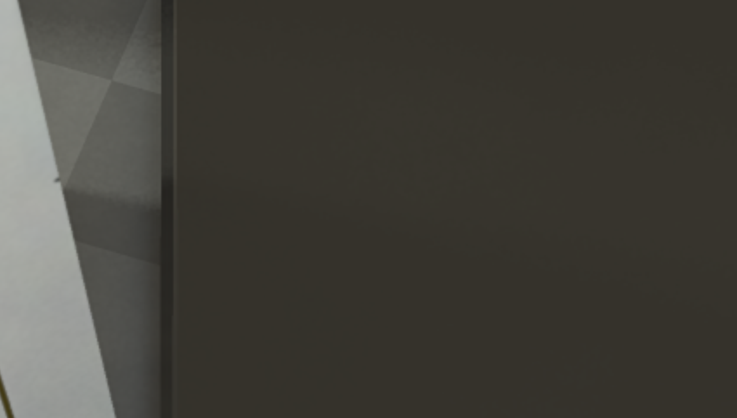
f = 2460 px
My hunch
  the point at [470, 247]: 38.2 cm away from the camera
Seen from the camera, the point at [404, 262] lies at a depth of 27.8 cm.
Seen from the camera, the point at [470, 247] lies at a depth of 27.9 cm.
